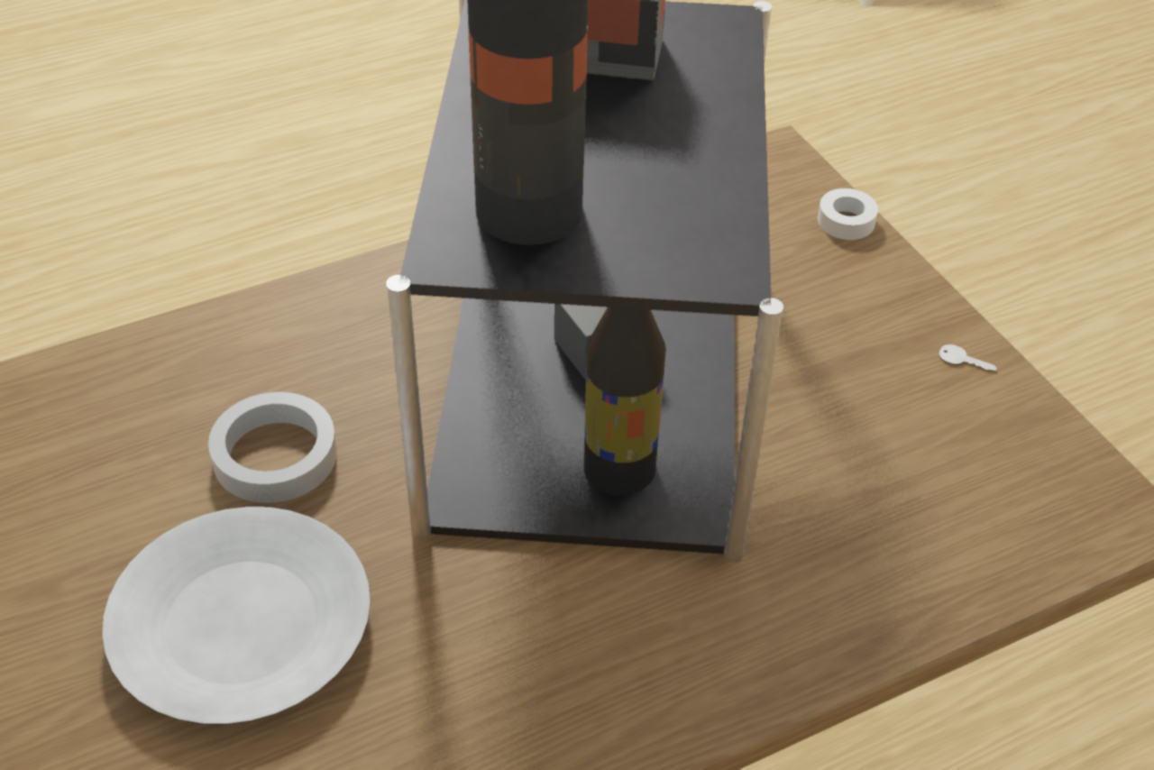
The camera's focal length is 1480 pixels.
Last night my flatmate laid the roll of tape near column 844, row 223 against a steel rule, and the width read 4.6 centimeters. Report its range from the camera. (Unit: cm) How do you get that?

Actual size ≈ 4.6 cm (your figure)
Edge pixels: (820, 208), (875, 219)
Size in pixels = sqrt((875 - 820)^2 + (219 - 208)^2) = 56 px
Distance from the camera = focal length * actual size / size in pixels = 1480 * 4.6 / 56 = 121.6 cm
